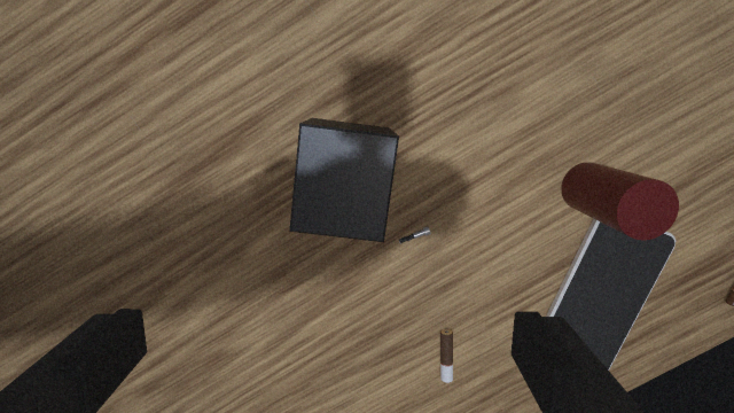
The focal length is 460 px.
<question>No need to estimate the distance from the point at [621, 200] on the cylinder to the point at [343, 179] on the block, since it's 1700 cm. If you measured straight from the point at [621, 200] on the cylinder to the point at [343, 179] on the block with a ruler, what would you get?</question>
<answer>I think there's been a mix-up: it looks like 17.1 cm, not 1700 cm.</answer>
